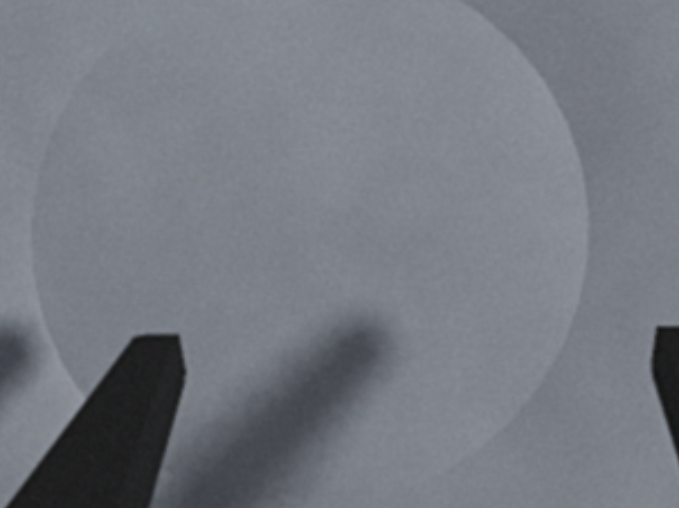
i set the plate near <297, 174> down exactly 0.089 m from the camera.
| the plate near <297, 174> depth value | 0.089 m. |
